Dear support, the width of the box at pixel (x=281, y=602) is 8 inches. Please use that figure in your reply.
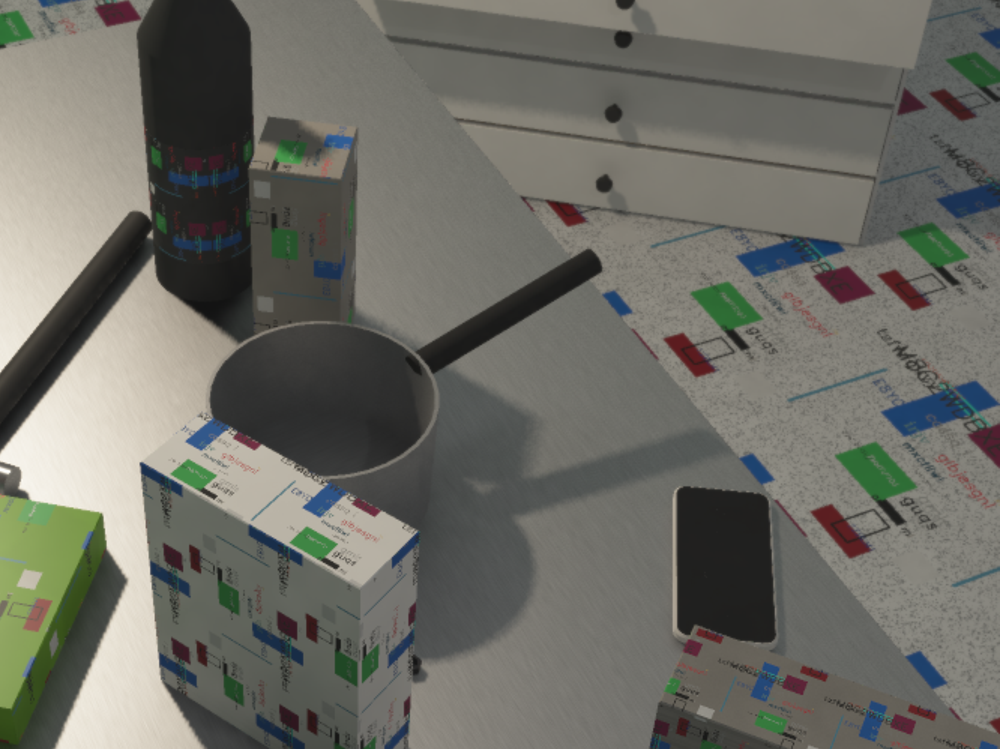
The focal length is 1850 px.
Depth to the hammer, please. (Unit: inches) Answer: Depth: 58 inches.
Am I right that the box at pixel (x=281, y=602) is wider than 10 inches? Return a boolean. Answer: false
